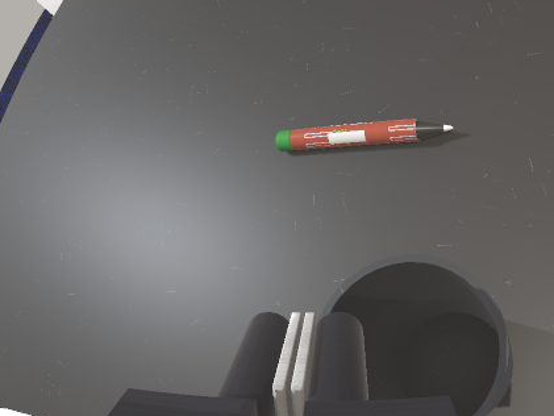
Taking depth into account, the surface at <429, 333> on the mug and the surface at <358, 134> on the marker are 147 millimeters apart.
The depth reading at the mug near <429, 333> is 237 millimeters.
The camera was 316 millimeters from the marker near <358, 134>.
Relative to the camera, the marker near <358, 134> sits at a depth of 316 millimeters.
